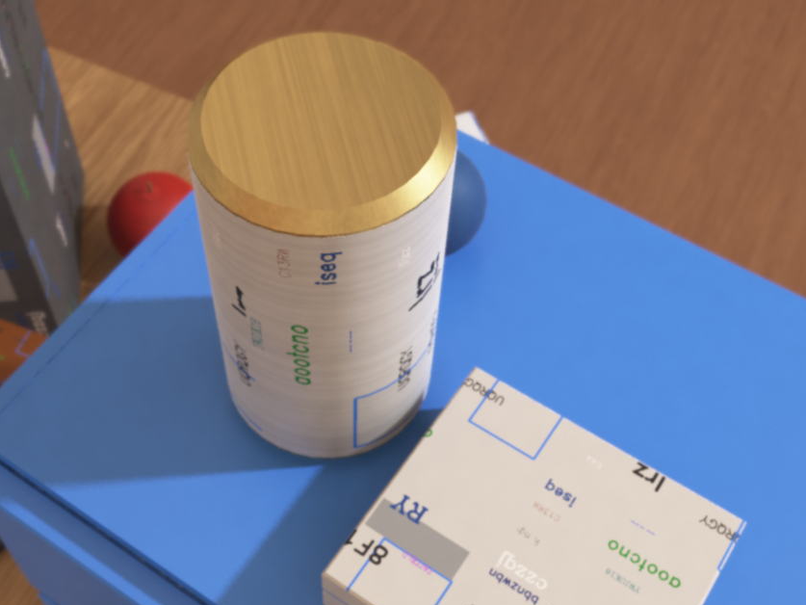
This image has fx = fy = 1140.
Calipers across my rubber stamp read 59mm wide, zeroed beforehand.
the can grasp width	63mm
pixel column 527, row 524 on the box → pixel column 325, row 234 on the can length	112mm
